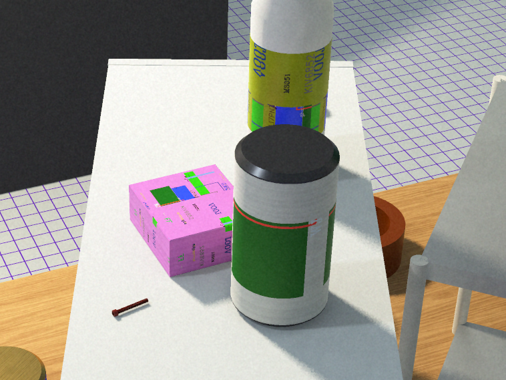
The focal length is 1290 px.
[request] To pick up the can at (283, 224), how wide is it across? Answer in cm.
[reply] 6.4 centimeters
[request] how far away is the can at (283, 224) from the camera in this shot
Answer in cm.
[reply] 80.1 centimeters
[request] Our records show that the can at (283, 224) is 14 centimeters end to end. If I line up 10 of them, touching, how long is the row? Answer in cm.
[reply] 140 centimeters
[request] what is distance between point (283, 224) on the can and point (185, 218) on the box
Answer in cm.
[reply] 12.3 centimeters
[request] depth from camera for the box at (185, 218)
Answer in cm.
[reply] 94.8 centimeters
